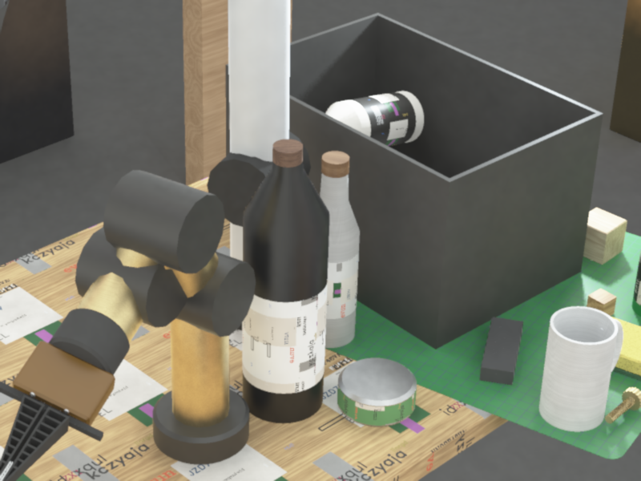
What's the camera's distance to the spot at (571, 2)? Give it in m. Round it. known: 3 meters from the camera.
The distance between the lens and the spot at (571, 2) is 3 meters.

